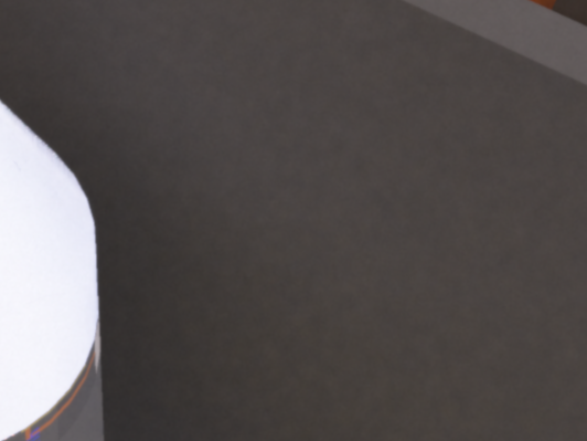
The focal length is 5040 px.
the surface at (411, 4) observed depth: 73.6 centimeters
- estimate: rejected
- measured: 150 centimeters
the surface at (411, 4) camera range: 150 centimeters
